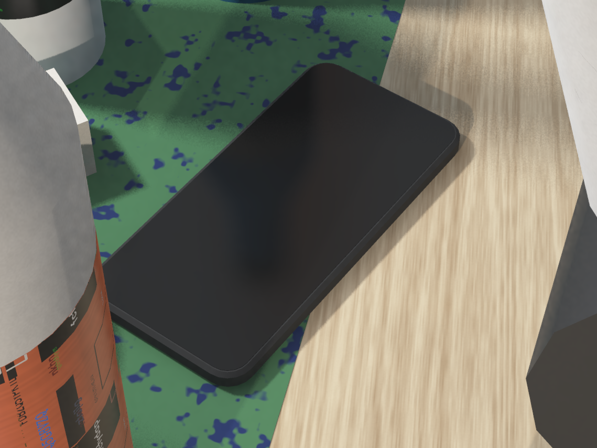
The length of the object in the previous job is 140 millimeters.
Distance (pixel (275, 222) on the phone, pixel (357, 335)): 54 millimeters
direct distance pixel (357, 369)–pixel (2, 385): 197 millimeters
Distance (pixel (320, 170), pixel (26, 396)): 236 millimeters
